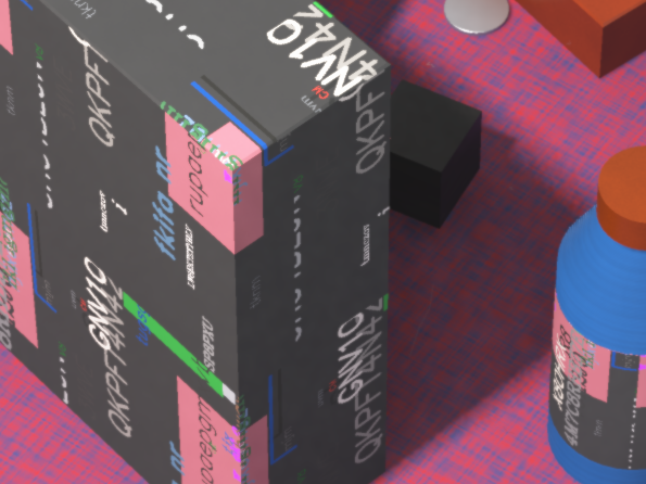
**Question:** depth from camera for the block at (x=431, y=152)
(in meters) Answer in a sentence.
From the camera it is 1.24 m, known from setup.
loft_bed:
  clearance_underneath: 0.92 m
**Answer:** The range from the camera to the block at (x=431, y=152) is 1.24 m.

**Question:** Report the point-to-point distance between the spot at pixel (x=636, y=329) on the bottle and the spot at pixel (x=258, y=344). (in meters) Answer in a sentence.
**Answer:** The vector from the spot at pixel (x=636, y=329) on the bottle to the spot at pixel (x=258, y=344) has a length of 0.1 m.

